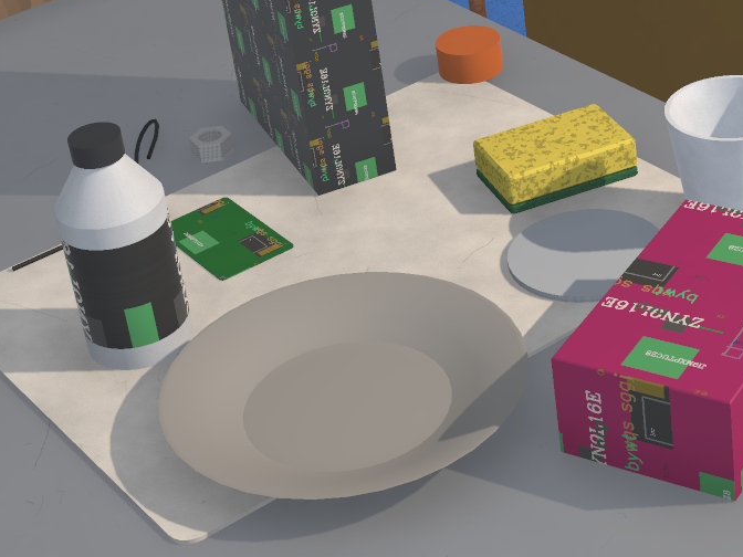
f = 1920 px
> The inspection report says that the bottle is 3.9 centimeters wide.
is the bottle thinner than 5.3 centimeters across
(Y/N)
Y.
